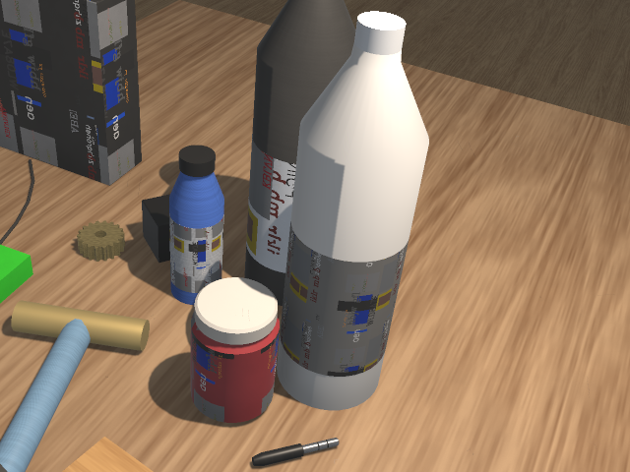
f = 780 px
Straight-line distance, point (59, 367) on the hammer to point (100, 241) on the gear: 172 millimeters.
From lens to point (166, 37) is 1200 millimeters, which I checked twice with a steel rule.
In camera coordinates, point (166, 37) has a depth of 1200 millimeters.
